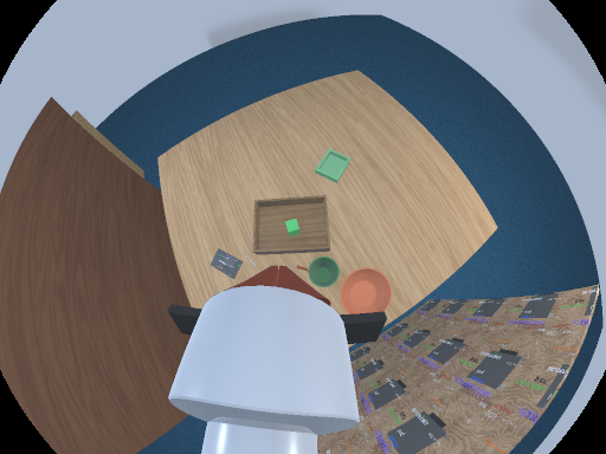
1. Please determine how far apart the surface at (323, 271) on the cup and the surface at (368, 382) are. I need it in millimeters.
628
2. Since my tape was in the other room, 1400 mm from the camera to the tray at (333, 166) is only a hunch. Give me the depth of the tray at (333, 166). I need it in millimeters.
605
